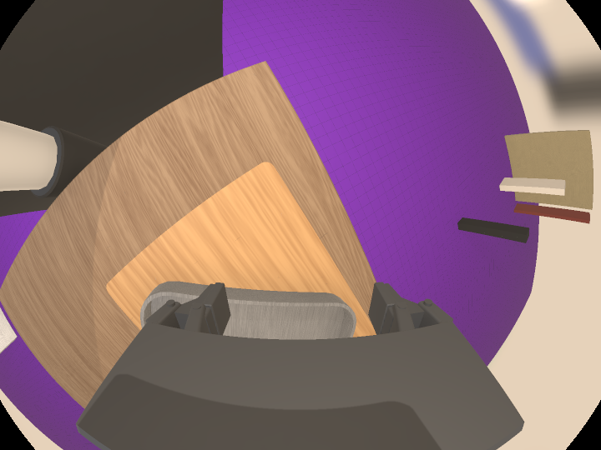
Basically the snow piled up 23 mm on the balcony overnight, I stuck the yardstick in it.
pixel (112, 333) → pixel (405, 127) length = 1376 mm.
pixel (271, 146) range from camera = 223 mm.
